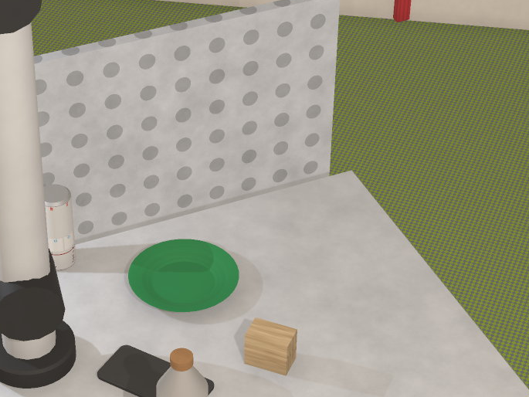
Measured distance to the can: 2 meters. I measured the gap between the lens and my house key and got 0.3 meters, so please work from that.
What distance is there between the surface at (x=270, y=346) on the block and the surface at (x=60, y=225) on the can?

0.32 meters.

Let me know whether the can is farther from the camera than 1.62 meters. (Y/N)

Y.

